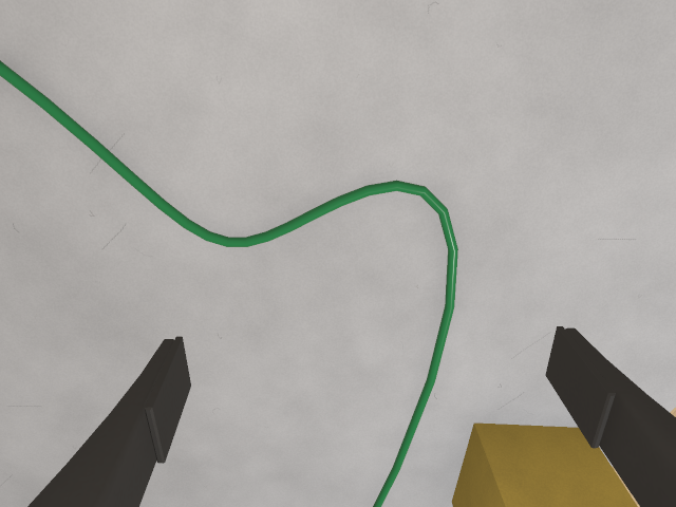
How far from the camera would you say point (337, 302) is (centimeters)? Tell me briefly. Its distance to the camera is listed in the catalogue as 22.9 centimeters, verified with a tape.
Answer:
It's 22.9cm away.
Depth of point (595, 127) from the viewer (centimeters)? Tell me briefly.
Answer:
Depth: 19.6cm.
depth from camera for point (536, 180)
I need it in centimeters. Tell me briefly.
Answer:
The depth is 20.5cm.
